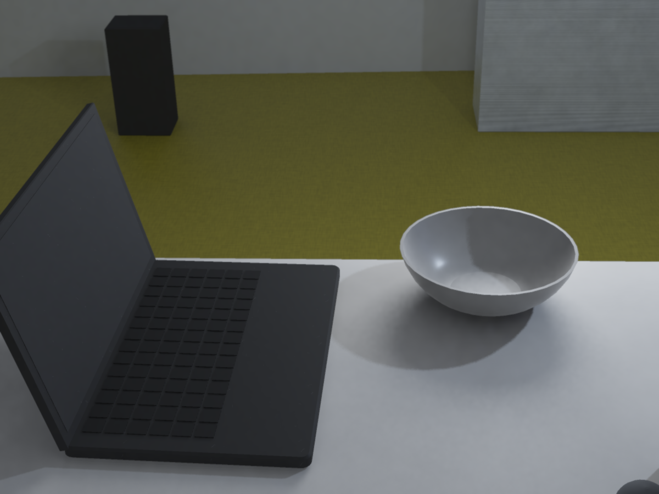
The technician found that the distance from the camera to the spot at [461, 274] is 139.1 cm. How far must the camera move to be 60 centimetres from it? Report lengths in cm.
79.1 centimetres.
